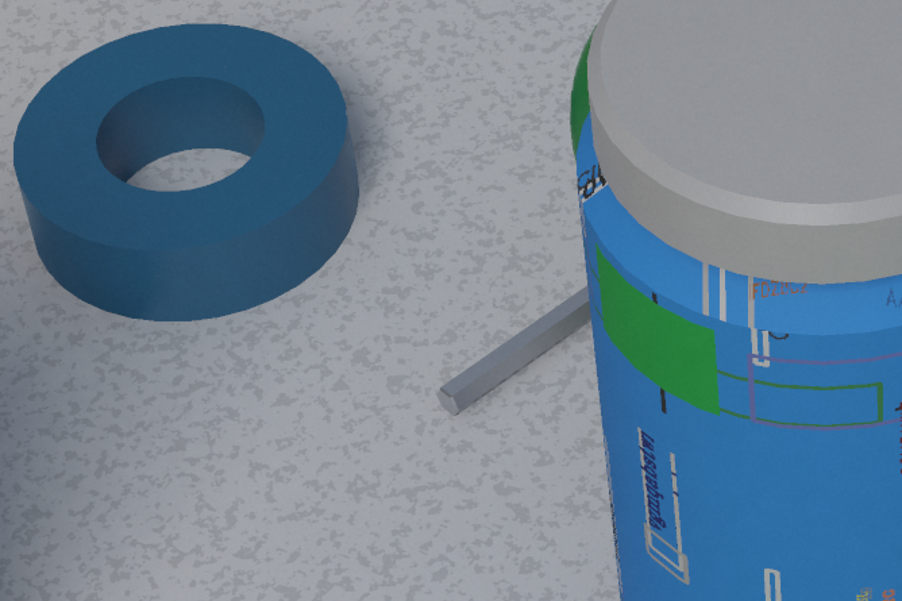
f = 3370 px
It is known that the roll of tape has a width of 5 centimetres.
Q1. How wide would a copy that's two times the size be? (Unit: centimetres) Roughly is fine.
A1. 10

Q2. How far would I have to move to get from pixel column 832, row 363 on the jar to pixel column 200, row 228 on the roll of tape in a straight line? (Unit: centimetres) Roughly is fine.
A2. 17

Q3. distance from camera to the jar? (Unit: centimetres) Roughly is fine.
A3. 37

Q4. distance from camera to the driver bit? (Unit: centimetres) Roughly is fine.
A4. 50

